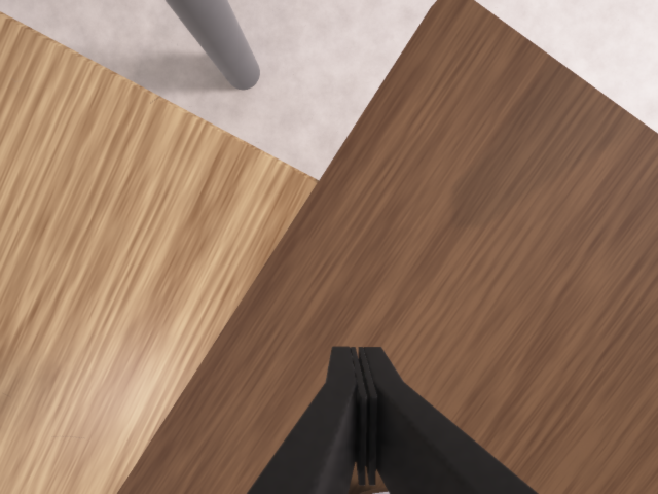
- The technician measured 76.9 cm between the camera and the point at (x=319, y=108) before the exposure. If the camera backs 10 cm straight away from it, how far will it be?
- 86.9 cm
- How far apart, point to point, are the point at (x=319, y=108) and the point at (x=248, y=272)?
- Approximately 67.4 cm
